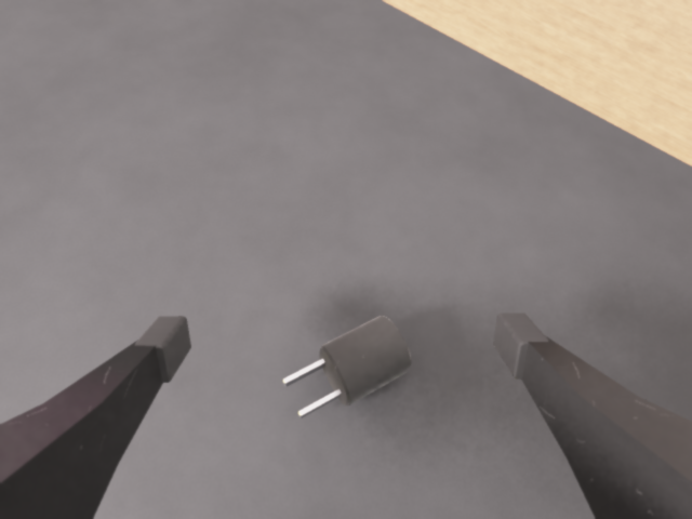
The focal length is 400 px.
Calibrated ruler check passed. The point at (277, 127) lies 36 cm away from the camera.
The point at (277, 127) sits 36 cm from the camera.
